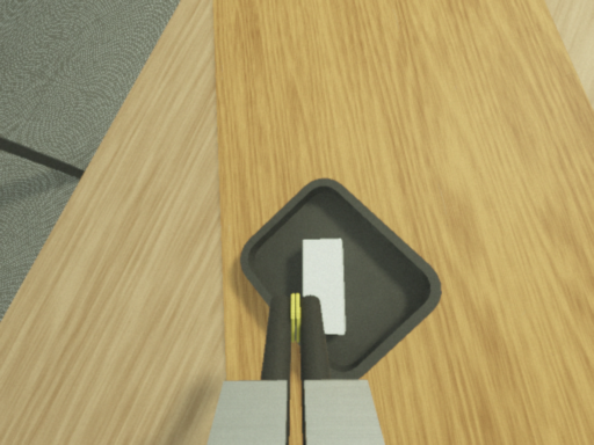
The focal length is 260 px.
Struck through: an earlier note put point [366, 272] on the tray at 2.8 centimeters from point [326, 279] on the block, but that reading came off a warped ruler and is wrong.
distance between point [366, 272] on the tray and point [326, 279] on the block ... 3.7 centimeters
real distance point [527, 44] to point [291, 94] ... 21.4 centimeters
